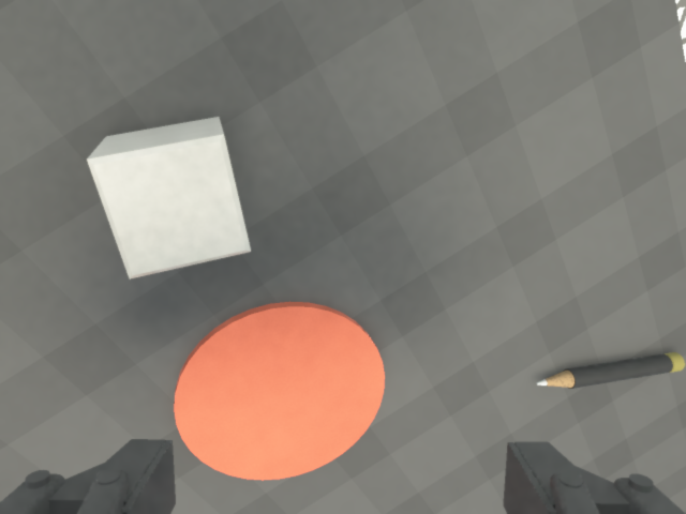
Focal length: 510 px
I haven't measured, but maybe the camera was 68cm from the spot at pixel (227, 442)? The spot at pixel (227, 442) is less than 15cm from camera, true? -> nope
